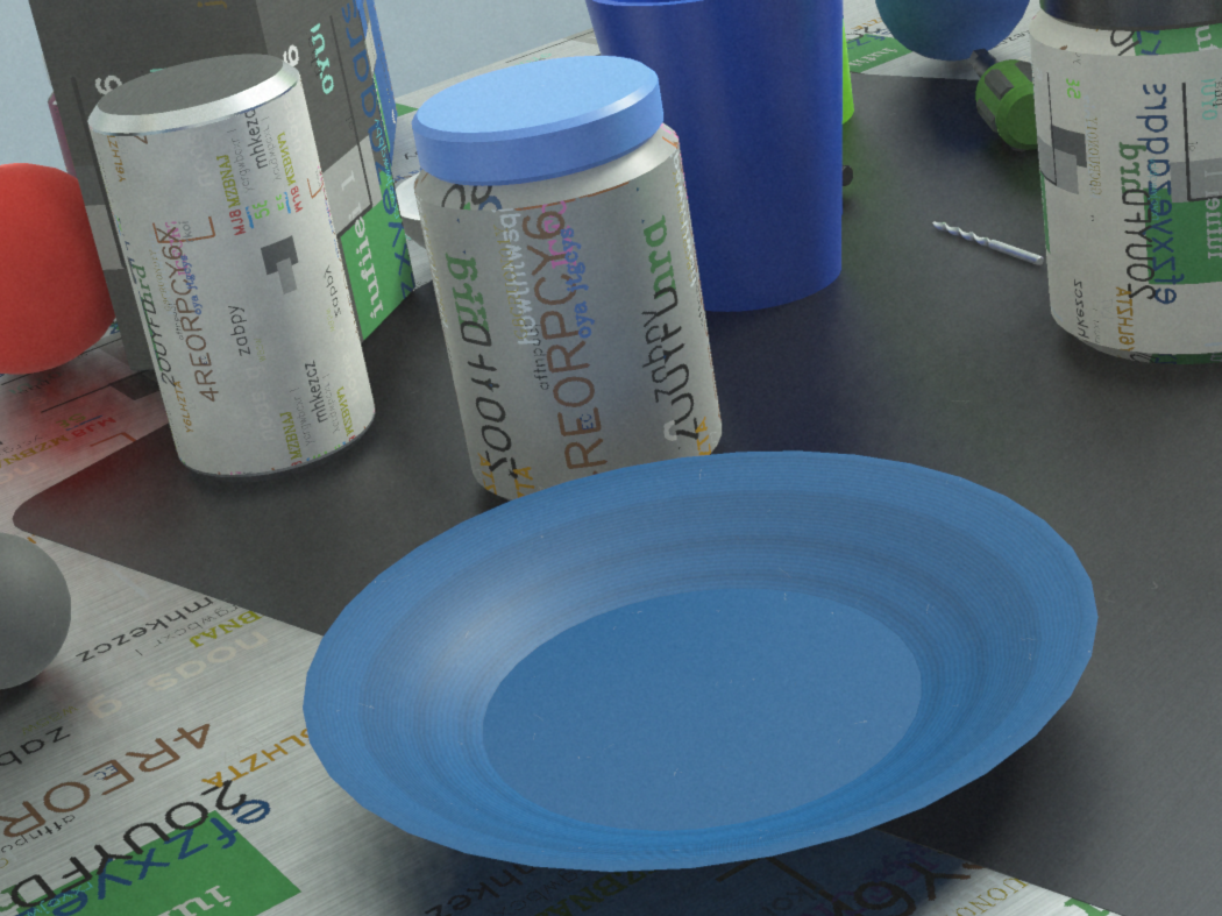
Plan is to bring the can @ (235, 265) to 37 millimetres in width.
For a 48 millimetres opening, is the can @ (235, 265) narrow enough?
nope
